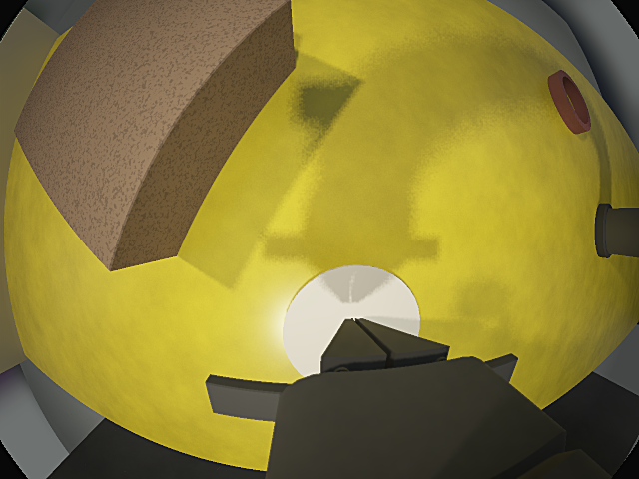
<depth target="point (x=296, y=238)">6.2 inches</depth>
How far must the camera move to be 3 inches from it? 3.2 inches
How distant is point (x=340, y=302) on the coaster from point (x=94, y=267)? 9.1 inches
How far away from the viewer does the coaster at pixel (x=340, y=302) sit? 6.2 inches
